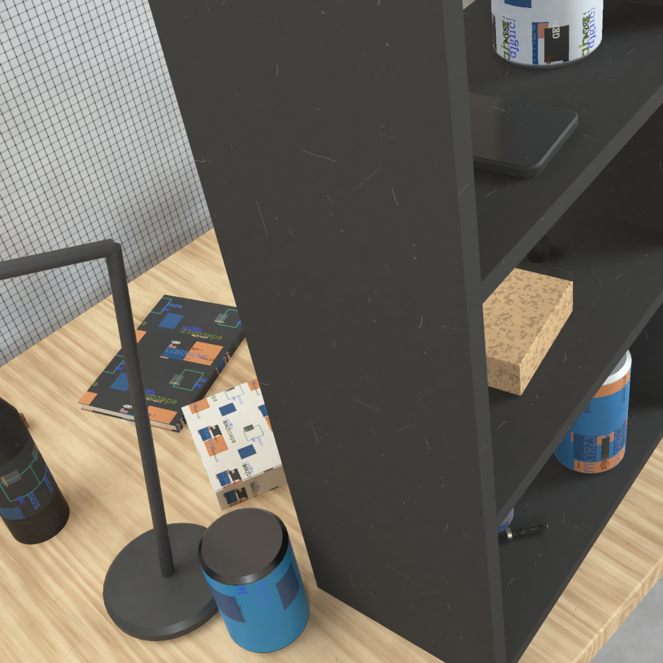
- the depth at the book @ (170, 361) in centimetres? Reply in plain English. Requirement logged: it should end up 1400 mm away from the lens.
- 109.5 centimeters, roughly.
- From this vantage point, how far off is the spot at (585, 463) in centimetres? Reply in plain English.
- Maybe 87.1 centimeters.
